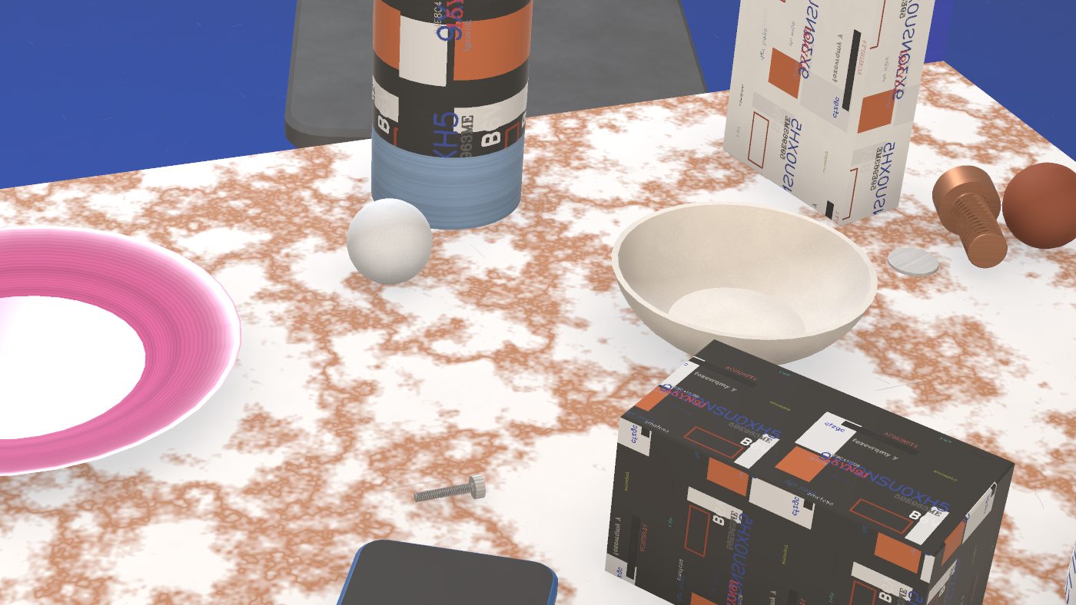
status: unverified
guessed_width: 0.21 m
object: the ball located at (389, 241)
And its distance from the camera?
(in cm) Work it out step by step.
True span ≈ 3.9 cm
Edges: (359, 211), (419, 271)
Apparent span = sqrt((419 - 359)^2 + (271 - 211)^2) = 85 px
Focal length ≈ 1950 px
Depth = focal length * true span / apparent span = 1950 * 3.9 / 85 = 89.5 cm
